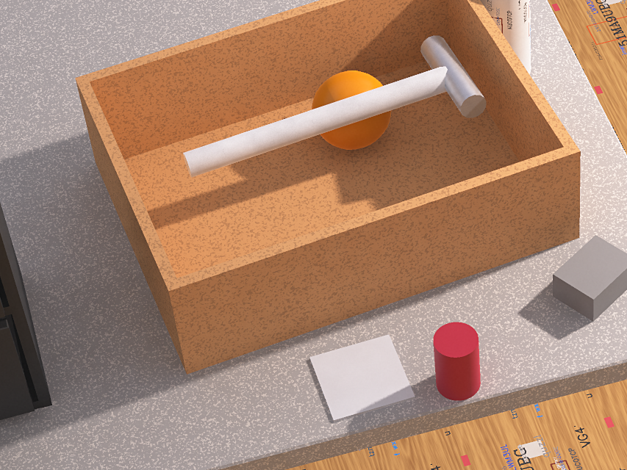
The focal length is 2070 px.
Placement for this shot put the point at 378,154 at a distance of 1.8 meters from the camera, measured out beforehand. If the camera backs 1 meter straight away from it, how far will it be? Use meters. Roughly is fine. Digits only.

2.8

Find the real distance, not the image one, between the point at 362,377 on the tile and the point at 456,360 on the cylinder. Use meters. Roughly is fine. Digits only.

0.1

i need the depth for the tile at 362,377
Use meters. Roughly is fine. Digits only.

1.6

